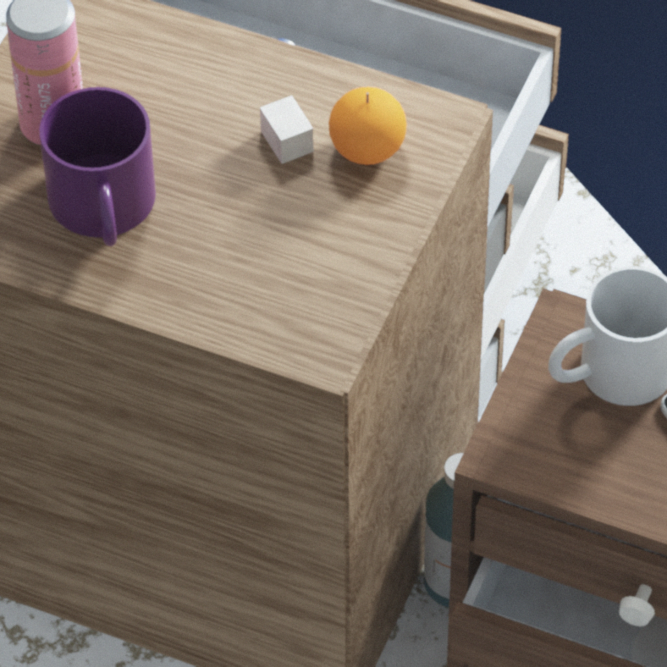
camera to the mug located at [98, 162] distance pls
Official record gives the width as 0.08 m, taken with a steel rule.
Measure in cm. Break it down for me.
True size = 8.0 cm (your figure)
Edge pixels: (44, 171), (152, 162)
Size in the image = √((152 − 44)² + (171 − 162)²) = 108 px
Focal length ≈ 3170 px
Distance from the camera = focal length × true size ÷ size in the image = 3170 × 8.0 ÷ 108 = 234.8 cm
